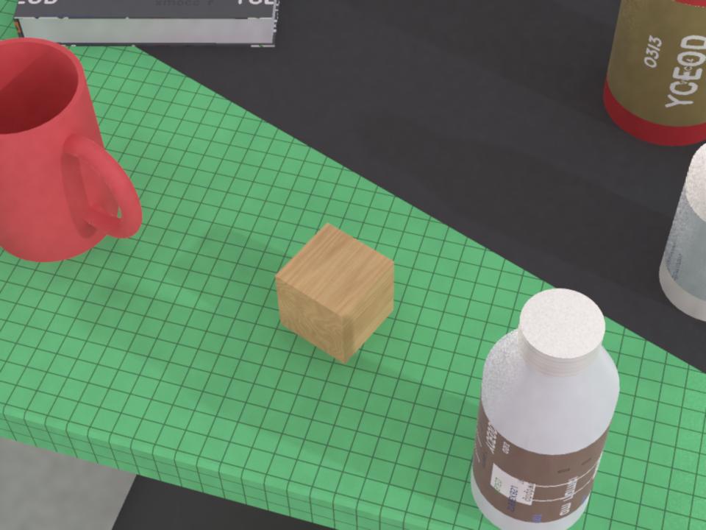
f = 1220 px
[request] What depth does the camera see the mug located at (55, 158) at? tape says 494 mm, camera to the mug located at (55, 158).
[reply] 494 mm.
